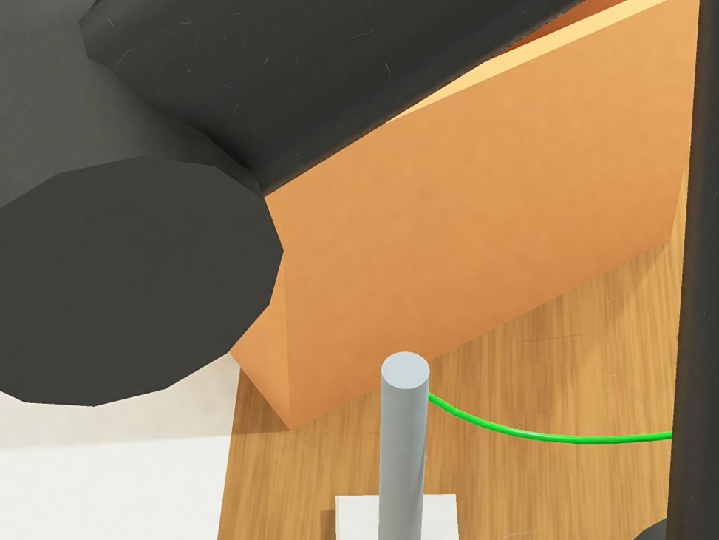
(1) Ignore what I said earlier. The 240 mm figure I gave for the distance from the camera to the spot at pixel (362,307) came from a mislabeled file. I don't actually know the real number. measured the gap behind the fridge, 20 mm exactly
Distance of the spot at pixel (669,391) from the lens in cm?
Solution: 108.4
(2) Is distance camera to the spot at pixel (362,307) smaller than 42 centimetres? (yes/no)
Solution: No.
